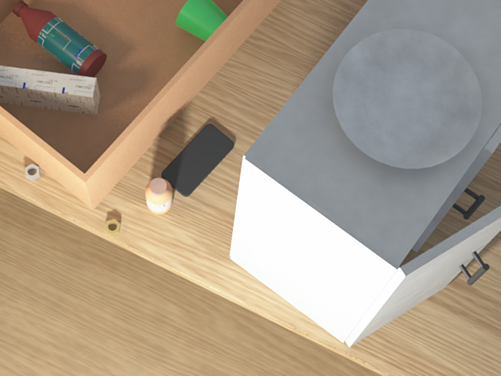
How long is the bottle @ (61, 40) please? Roughly 0.7 ft.
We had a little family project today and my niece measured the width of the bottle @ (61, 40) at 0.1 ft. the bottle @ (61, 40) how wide 0.1 ft.
